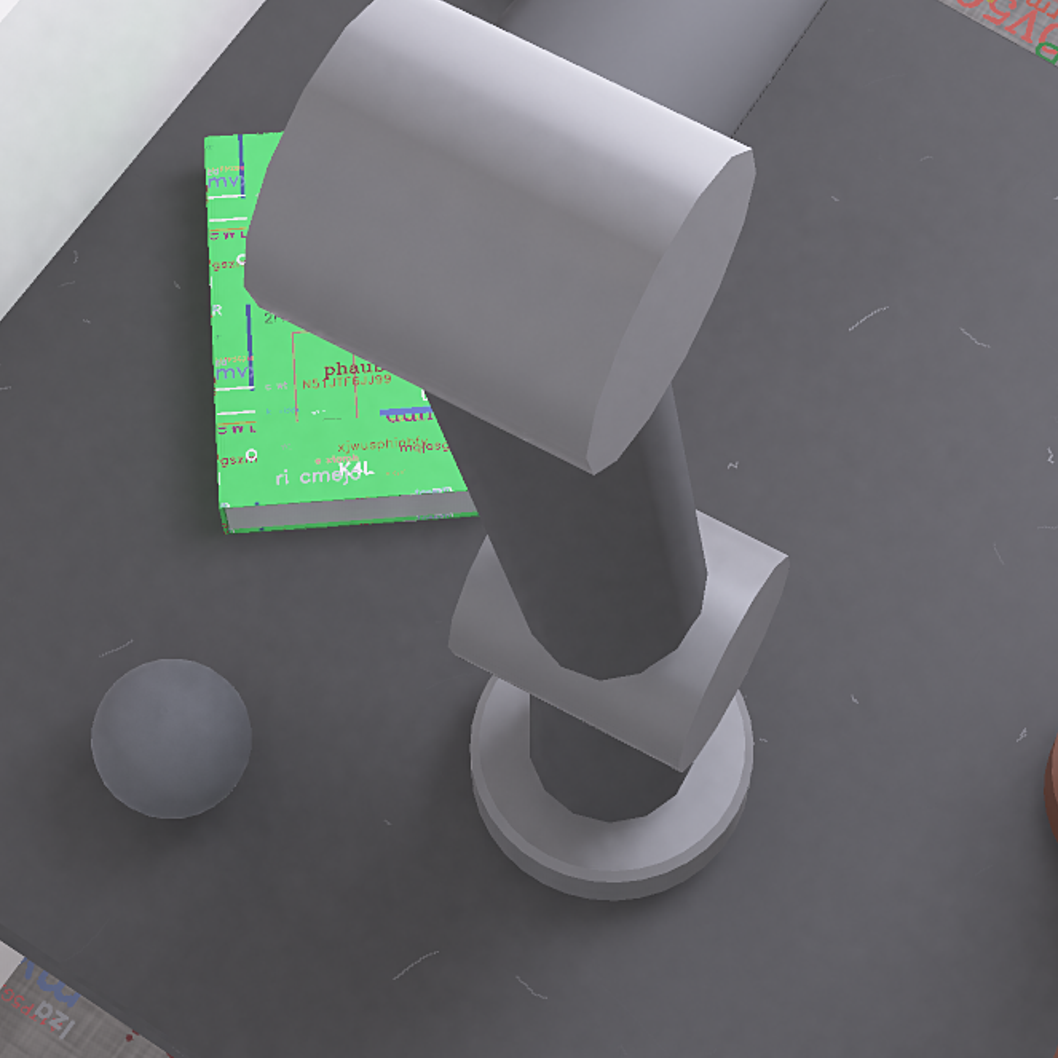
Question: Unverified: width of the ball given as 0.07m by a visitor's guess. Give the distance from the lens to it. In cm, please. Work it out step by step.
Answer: Actual span ≈ 7.0 cm
Edges: (91, 738), (251, 738)
Apparent span = 251 − 91 = 160 px
Focal length ≈ 3420 px
Depth = focal length × actual span / apparent span = 3420 × 7.0 / 160 = 149.6 cm
